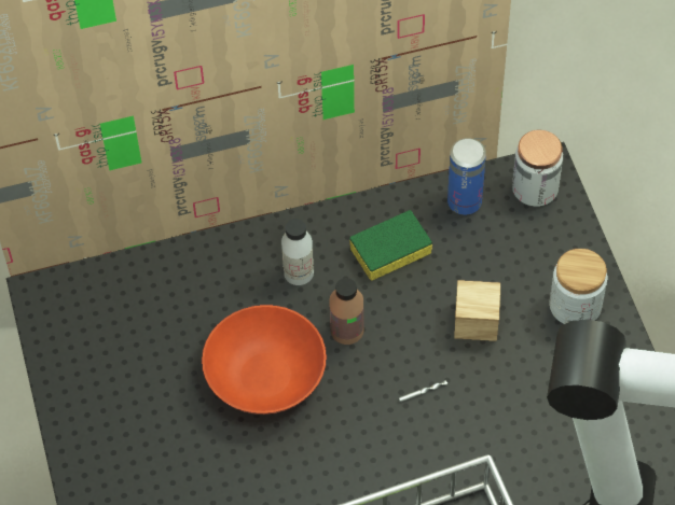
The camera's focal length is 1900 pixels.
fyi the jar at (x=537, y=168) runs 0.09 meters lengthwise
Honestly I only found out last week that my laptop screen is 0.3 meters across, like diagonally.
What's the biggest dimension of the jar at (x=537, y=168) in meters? 0.09 meters
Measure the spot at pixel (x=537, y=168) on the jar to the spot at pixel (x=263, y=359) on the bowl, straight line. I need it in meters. 0.37 meters
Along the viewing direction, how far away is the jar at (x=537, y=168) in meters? 2.11 meters
